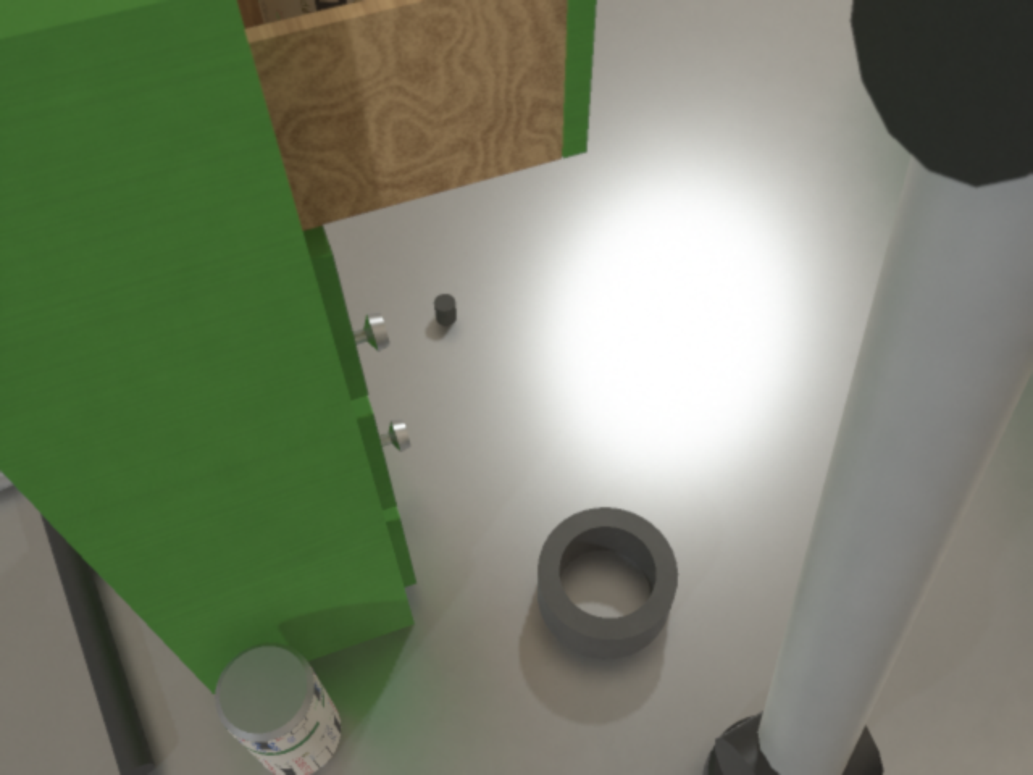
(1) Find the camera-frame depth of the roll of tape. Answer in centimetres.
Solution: around 83.6 cm
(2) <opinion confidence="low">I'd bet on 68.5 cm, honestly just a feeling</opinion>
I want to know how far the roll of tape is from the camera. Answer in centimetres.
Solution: around 83.6 cm
